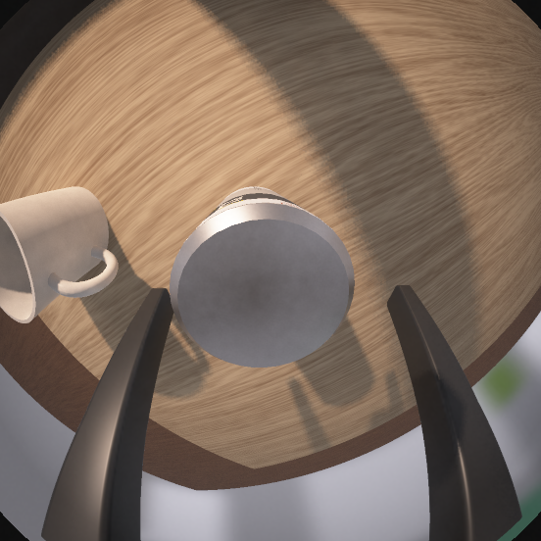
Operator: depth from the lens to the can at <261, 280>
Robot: about 69 millimeters
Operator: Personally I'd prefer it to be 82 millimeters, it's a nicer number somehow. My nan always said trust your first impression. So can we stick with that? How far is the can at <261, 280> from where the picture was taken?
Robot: about 69 millimeters
